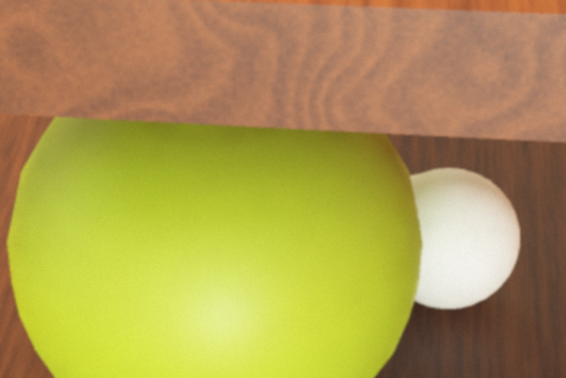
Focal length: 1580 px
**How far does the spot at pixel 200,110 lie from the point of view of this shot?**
Looks like 146 mm.

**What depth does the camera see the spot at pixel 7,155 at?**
About 379 mm.

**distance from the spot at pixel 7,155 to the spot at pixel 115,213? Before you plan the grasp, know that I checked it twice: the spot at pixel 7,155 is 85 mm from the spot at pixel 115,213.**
85 mm, going by the figure you gave.

